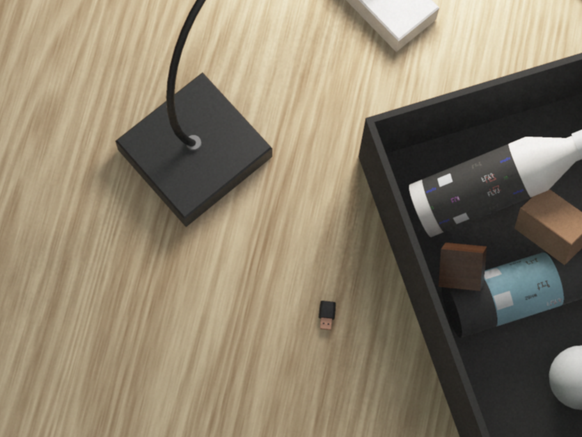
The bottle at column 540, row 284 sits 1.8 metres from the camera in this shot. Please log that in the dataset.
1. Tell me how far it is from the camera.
1.8 metres
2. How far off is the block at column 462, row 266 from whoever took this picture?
1.76 metres
